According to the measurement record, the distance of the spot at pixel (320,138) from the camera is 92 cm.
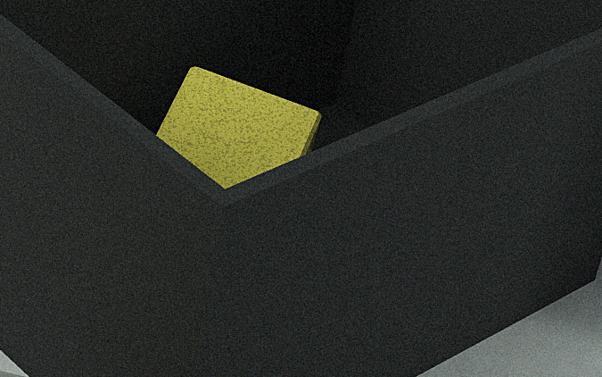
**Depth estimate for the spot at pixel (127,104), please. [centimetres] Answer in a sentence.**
In camera coordinates, the spot at pixel (127,104) has a depth of 84 cm.

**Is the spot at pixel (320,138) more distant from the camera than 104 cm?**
no

